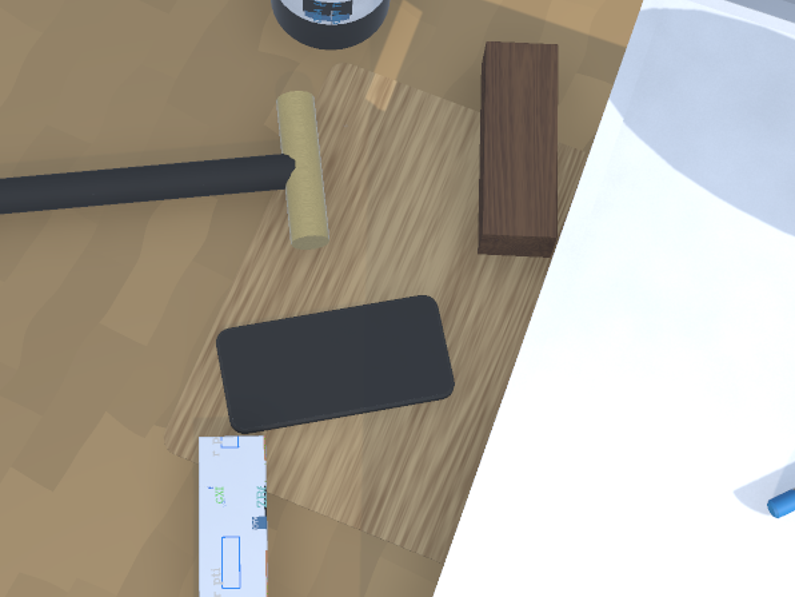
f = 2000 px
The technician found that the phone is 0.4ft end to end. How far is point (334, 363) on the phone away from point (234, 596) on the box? about 0.5ft
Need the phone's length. 0.4ft
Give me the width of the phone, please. about 0.2ft
